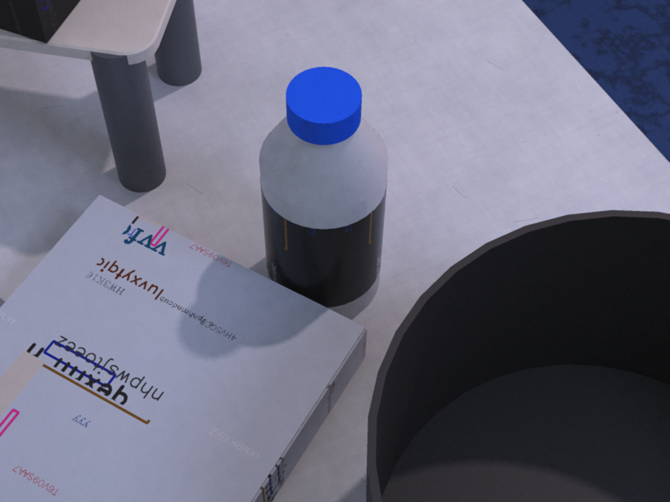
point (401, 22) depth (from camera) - 65 cm
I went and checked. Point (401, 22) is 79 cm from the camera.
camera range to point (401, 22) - 79 cm
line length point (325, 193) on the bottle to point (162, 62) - 23 cm
